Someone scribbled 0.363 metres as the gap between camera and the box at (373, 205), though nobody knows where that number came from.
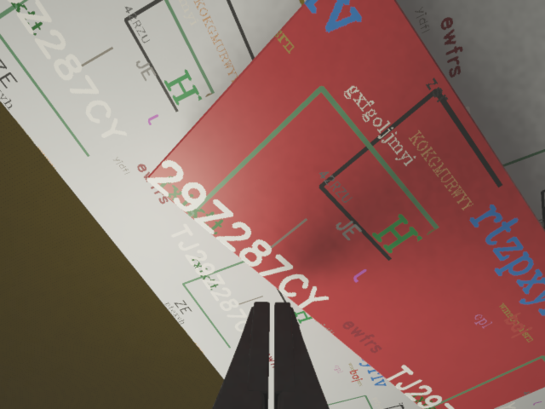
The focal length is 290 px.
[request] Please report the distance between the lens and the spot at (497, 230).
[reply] Around 0.13 metres.
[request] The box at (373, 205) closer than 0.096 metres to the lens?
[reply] No.
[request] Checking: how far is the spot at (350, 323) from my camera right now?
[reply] Around 0.156 metres.
